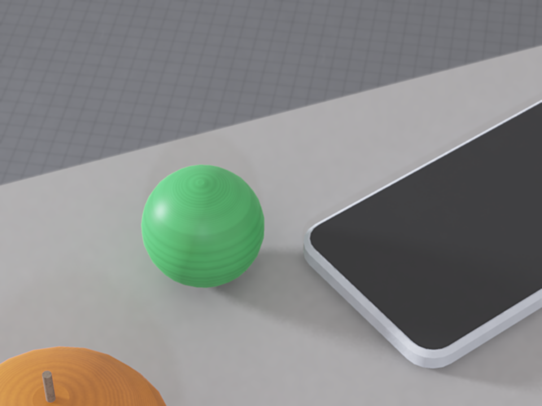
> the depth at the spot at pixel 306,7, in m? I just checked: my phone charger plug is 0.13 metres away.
2.31
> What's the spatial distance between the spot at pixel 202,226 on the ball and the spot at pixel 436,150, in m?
0.112
